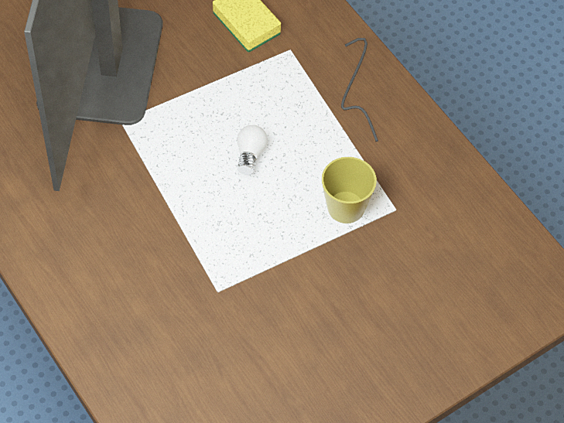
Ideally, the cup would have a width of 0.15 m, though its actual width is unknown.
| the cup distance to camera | 2.41 m |
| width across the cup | 0.08 m |
